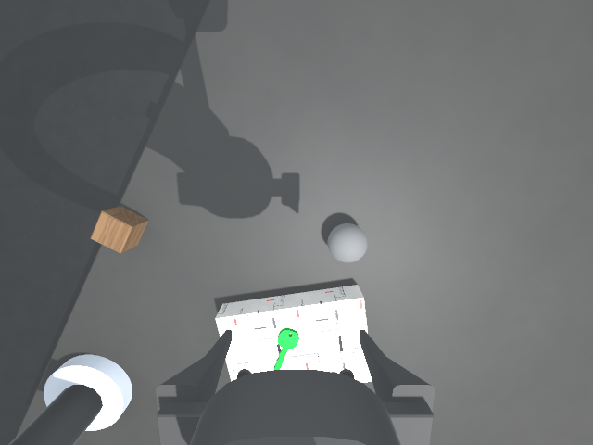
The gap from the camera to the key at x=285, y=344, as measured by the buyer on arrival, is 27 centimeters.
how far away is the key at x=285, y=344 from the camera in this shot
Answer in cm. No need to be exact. 27 centimeters
